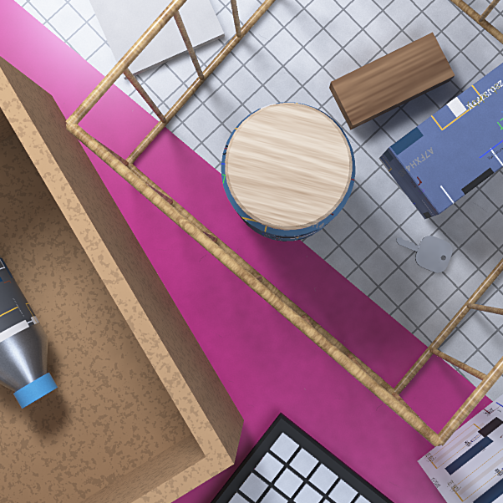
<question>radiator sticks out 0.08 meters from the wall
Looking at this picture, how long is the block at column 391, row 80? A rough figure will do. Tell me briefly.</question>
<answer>Maybe 0.09 meters.</answer>
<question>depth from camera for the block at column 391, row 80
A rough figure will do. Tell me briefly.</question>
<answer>Looks like 0.75 meters.</answer>
